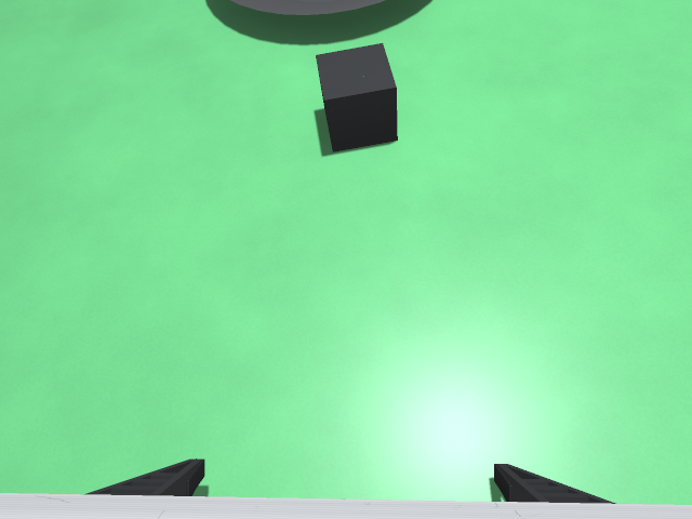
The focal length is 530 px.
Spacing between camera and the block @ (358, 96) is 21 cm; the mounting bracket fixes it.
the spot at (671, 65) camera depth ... 24 cm
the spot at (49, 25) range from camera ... 31 cm
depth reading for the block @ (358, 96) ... 21 cm
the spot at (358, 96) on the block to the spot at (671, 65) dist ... 15 cm
